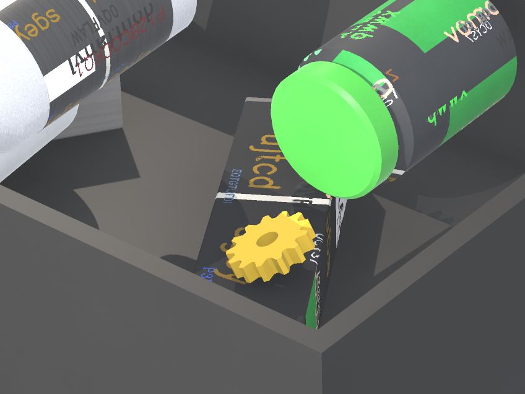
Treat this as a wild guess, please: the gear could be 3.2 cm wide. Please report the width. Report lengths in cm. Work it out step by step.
Depth ~ 89.9 cm
Opposite edges: (230, 267), (311, 226)
Apparent size = sqrt((311 - 230)**2 + (267 - 226)**2) = 91 px
Focal length ~ 2300 px
True size = depth * apparent size / focal length = 89.9 * 91 / 2300 = 3.6 cm
